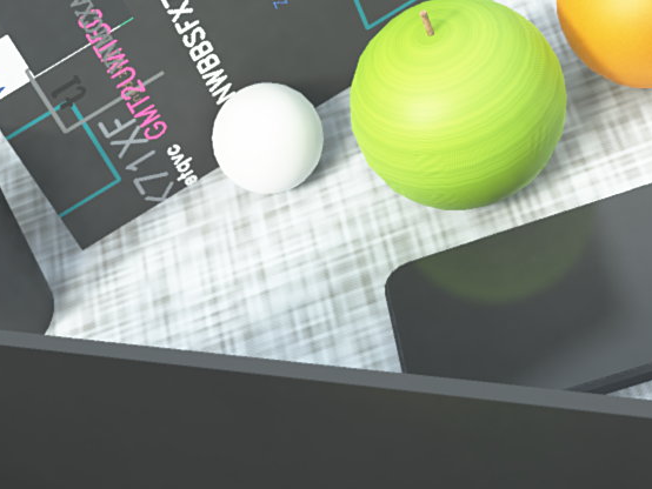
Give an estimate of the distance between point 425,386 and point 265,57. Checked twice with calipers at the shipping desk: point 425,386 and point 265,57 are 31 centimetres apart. 31 centimetres
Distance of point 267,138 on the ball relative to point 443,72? 8.5 centimetres
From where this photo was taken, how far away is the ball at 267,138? 62 centimetres
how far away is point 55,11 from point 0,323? 12 centimetres
